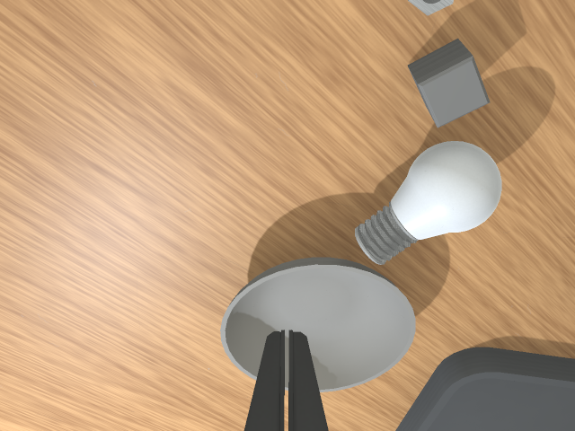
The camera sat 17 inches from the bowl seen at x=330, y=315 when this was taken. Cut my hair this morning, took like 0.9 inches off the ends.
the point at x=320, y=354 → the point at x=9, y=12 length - 13.5 inches
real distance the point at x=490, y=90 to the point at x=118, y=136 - 9.4 inches
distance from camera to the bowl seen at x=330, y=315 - 17 inches
